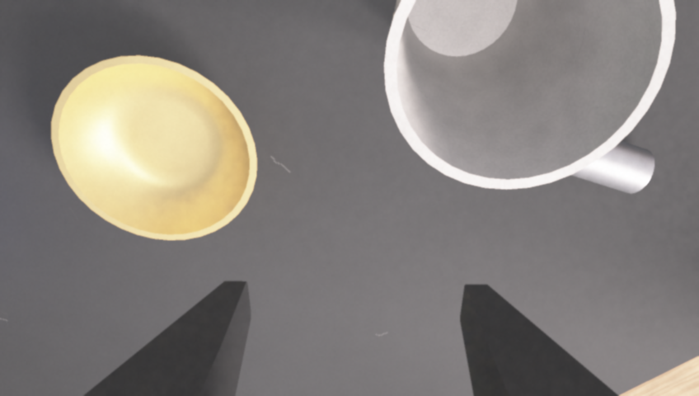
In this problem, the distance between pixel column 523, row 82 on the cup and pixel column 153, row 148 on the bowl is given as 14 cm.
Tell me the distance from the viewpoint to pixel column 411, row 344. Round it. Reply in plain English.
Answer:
Pixel column 411, row 344 is at a depth of 27 cm.
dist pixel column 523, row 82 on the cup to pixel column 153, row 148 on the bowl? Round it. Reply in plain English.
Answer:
Going straight from pixel column 523, row 82 on the cup to pixel column 153, row 148 on the bowl covers 14 cm.
